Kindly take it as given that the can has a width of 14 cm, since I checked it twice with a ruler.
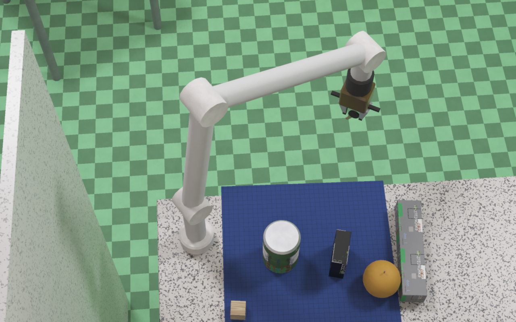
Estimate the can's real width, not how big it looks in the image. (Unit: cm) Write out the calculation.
Physical span = 14.0 cm (as stated)
So the width is 14.0 cm.
